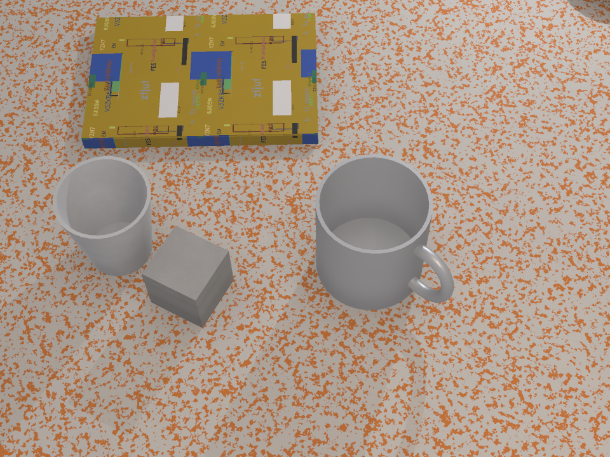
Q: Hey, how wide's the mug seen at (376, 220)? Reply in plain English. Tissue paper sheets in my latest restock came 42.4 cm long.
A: Probably around 8.8 cm.
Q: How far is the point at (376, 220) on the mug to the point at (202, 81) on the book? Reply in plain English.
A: Roughly 21.1 cm in a straight line.
